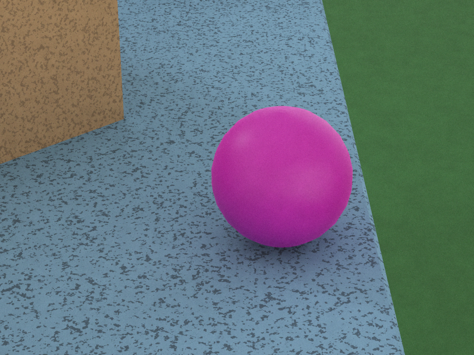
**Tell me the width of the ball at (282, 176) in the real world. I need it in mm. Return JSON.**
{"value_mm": 55}

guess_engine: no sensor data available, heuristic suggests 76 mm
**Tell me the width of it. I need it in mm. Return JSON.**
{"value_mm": 55}

